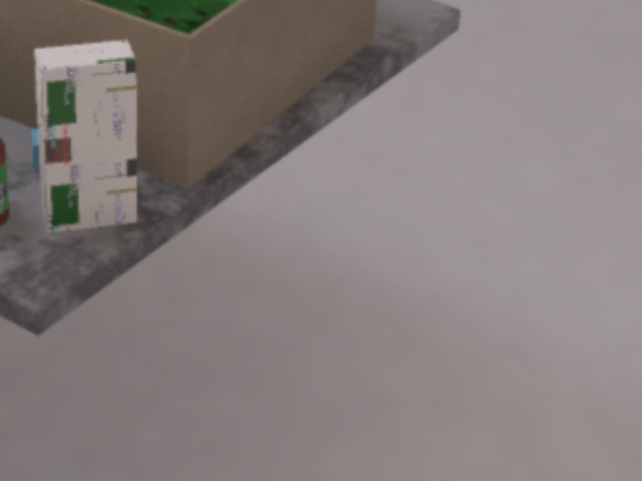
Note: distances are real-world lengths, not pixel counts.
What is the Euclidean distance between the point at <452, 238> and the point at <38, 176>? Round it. 1.3 m
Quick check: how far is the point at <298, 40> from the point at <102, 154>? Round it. 0.3 m
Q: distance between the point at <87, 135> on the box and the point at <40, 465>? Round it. 0.9 m
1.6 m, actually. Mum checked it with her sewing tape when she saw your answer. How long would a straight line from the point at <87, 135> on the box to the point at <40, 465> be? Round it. 1.6 m
